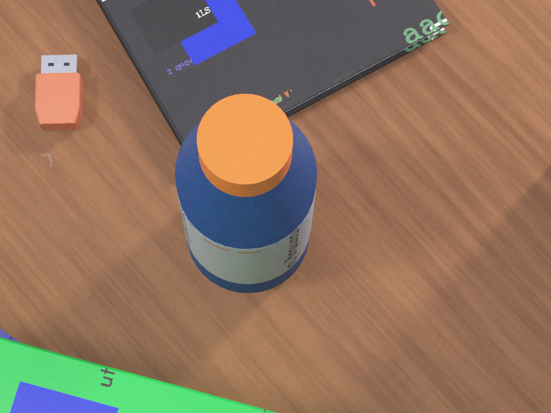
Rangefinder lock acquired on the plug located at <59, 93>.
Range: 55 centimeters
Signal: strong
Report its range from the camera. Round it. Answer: 55 centimeters.
